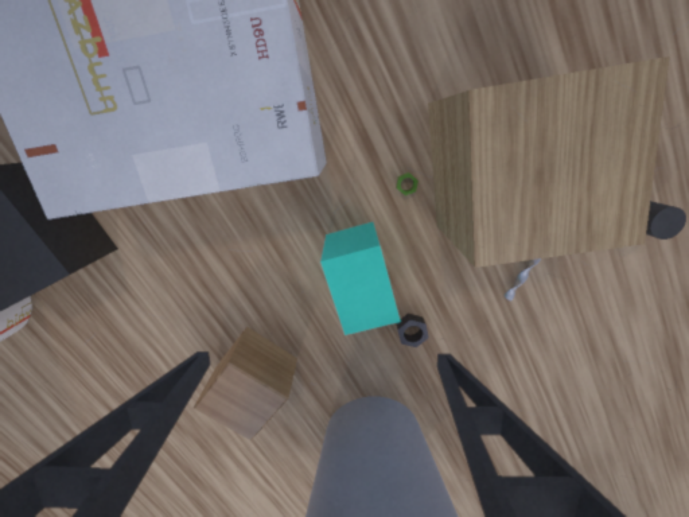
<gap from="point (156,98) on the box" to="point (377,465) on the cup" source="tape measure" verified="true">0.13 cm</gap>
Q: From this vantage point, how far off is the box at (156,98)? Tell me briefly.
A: Somewhere near 12.1 cm.
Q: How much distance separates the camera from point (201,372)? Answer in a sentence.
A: I'd estimate 9.7 cm.
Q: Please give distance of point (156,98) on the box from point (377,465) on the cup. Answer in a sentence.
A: It looks closer to 18 cm, so I'd double-check that 0.13 cm.
